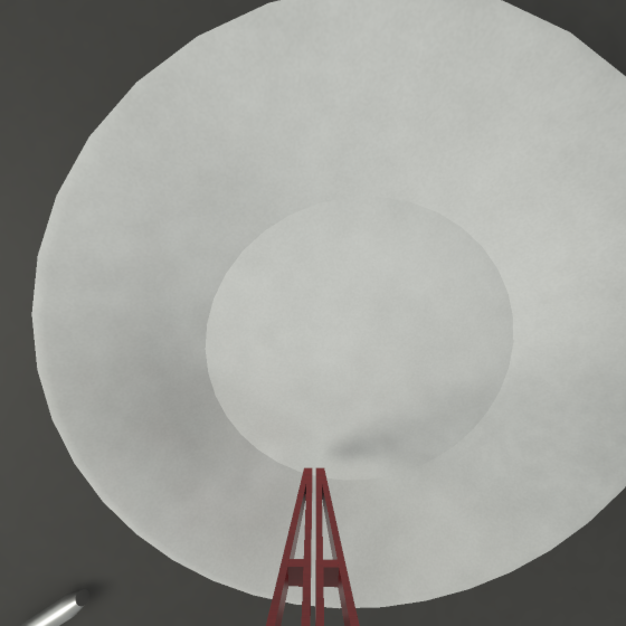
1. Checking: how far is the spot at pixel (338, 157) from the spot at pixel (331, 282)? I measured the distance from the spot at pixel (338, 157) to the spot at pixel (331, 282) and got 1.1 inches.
1.1 inches.
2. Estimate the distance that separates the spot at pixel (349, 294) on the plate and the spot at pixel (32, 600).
6.2 inches.
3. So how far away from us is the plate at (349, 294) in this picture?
3.3 inches.
